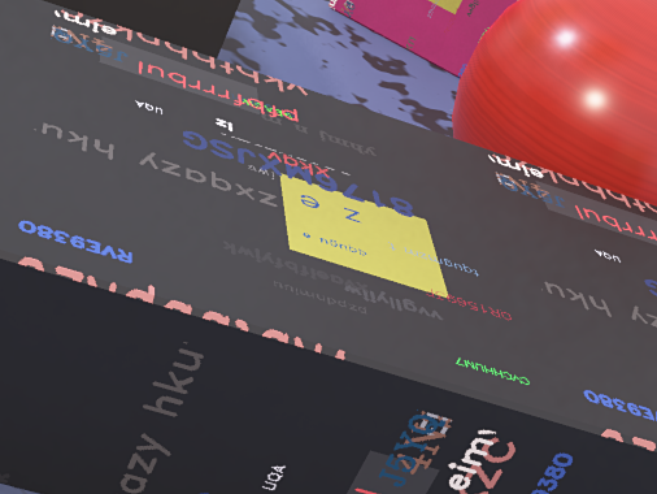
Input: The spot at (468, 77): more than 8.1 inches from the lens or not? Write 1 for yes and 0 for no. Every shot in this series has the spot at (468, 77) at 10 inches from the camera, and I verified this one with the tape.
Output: 1.
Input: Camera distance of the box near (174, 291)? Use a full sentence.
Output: In camera coordinates, the box near (174, 291) has a depth of 5.9 inches.
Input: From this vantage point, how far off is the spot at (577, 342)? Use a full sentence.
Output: Along the camera's viewing axis, the spot at (577, 342) is 7 inches out.
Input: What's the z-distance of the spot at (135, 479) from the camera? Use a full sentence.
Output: The spot at (135, 479) has a depth from the camera of 6.3 inches.
